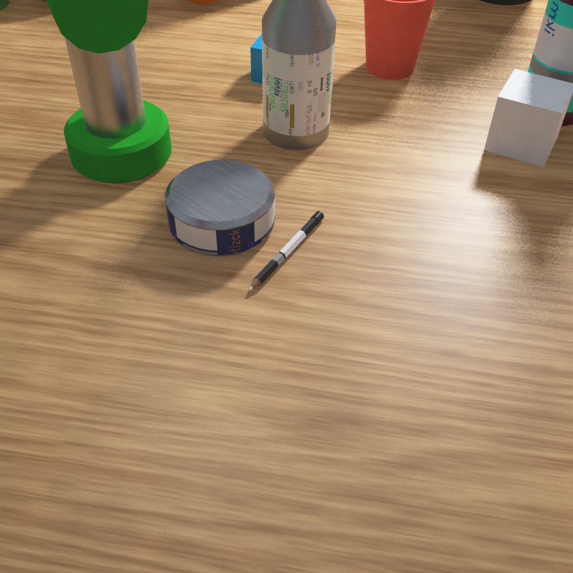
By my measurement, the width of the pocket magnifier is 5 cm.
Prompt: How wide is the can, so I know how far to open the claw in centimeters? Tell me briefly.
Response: About 8.2 centimeters across.

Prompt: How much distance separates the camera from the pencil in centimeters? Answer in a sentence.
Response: The pencil sits about 52.2 centimeters away.

